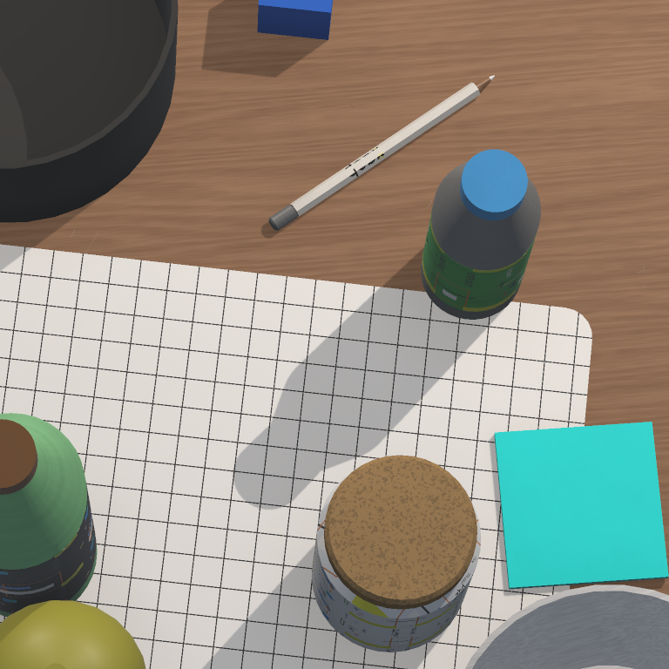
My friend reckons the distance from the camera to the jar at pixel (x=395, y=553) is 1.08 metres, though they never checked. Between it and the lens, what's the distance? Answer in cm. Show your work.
Actual size ≈ 7.4 cm
Edges: (316, 534), (473, 573)
Size in the image = √((473 − 316)² + (573 − 534)²) = 162 px
Focal length ≈ 3370 px
Depth = focal length × actual size / size in the image = 3370 × 7.4 / 162 = 153.9 cm
